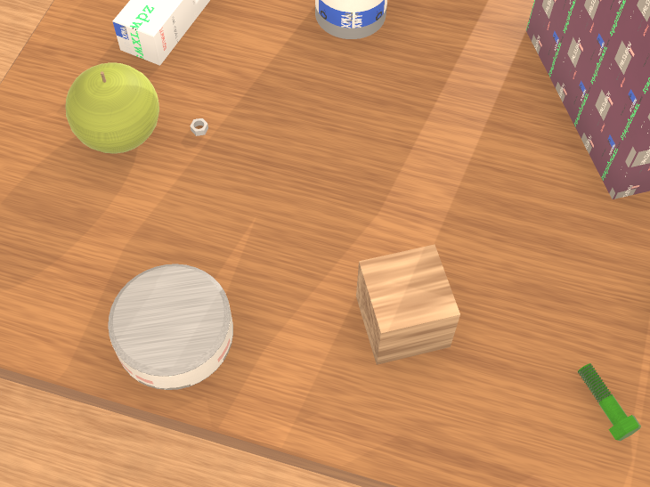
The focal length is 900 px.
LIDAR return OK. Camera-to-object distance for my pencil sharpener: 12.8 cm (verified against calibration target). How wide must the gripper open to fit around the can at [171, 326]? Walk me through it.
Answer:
Distance from the camera ≈ 62.2 cm
Edges: (110, 339), (231, 315)
Size in pixels = √((231 - 110)² + (339 - 315)²) = 123 px
True size = distance from the camera · size in pixels / focal length = 62.2 · 123 / 900 = 8.5 cm
